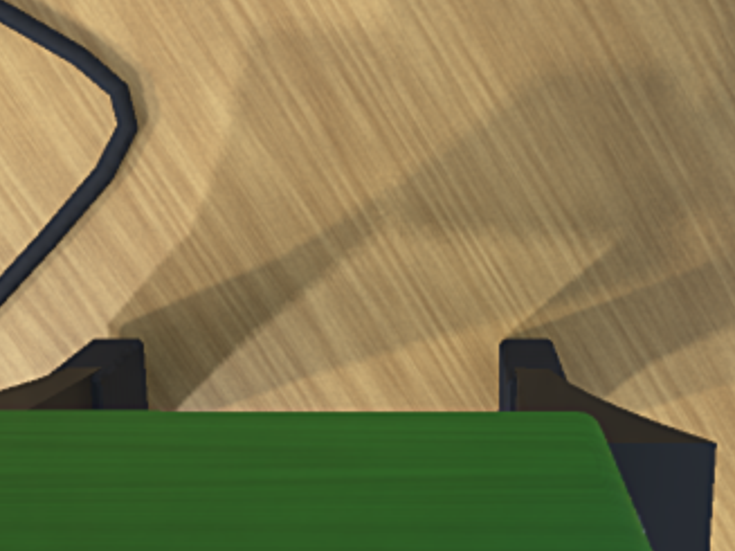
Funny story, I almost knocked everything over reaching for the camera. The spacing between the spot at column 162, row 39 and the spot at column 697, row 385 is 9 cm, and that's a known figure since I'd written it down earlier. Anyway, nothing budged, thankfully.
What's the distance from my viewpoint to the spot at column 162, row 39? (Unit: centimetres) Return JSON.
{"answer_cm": 13}
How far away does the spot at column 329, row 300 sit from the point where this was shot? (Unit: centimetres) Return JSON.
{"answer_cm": 14}
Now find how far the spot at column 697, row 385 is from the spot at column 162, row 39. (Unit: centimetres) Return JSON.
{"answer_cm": 9}
